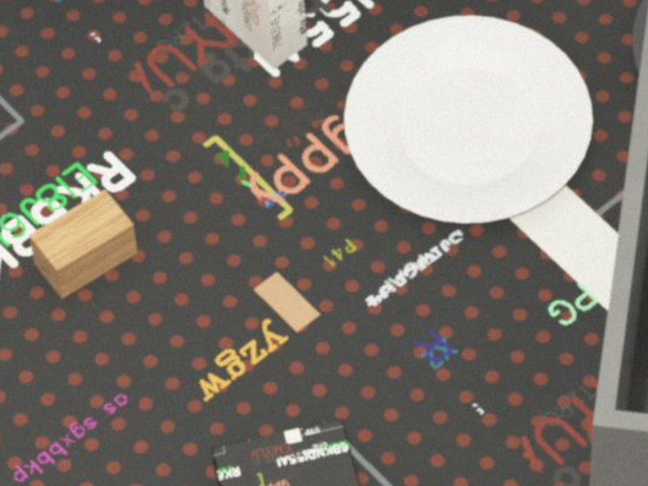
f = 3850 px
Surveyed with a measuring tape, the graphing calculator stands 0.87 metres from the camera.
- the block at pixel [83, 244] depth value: 2.46 metres
